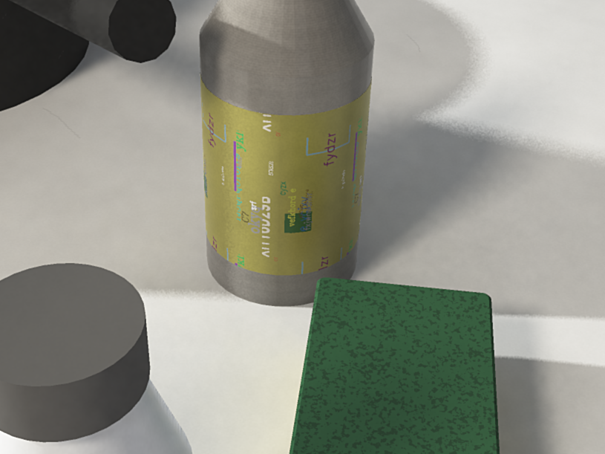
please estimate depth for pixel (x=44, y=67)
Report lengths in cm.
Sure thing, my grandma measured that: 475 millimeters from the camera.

47.5cm

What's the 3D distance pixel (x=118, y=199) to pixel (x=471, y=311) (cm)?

16.8cm

